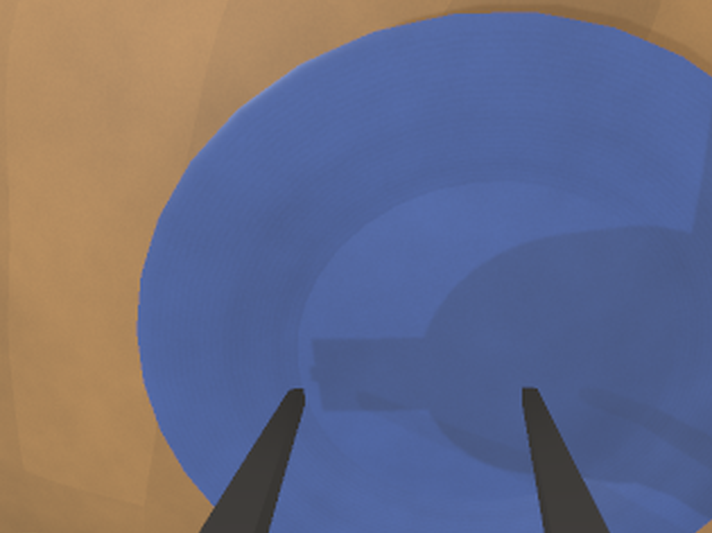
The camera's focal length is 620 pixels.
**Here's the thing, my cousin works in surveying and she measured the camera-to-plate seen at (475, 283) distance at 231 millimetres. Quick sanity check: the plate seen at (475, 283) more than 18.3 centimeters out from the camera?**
yes

